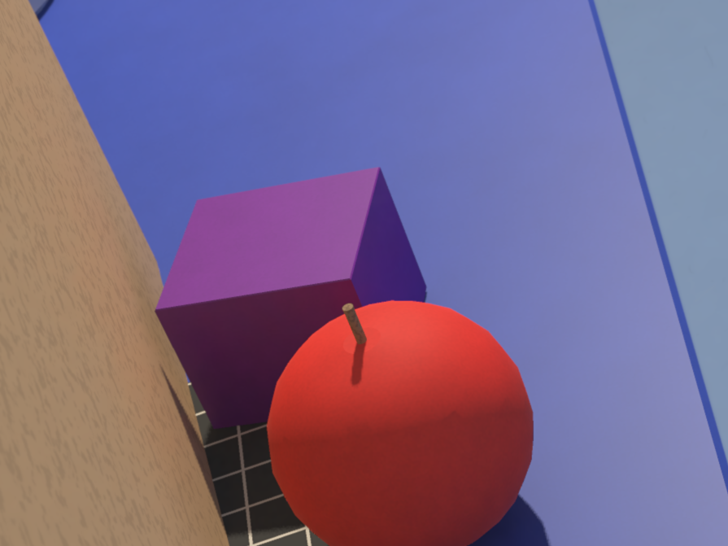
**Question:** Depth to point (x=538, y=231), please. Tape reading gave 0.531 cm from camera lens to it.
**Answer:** I think there's been a mix-up: it looks like 0.531 m, not 0.531 cm.

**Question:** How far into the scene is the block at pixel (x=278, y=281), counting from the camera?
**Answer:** 0.473 m

